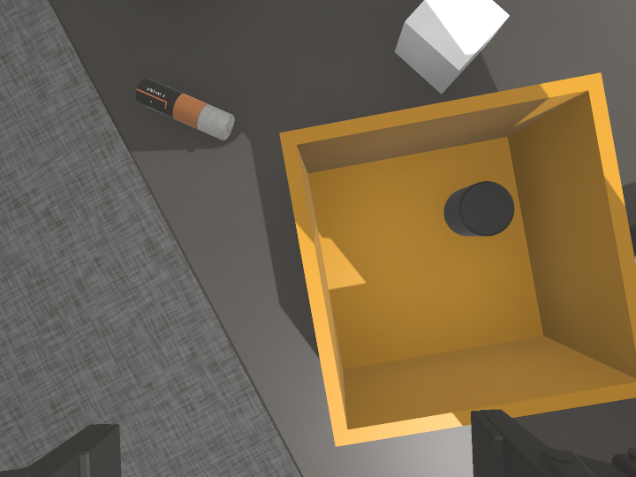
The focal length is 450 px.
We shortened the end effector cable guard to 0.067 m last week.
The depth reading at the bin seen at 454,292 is 0.237 m.
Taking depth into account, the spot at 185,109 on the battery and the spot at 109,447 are 0.167 m apart.
